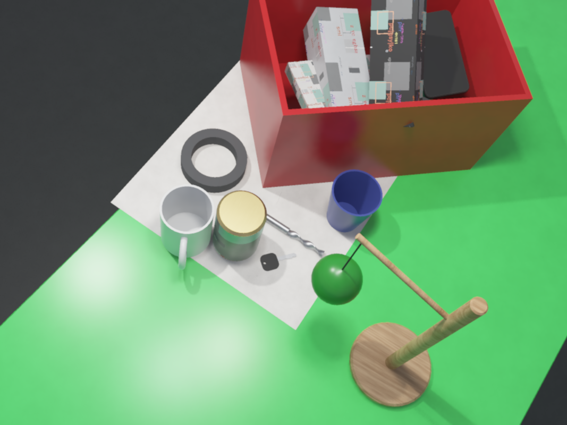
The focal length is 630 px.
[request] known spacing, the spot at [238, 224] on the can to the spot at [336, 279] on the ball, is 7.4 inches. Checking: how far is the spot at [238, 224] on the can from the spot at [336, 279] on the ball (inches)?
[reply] 7.4 inches
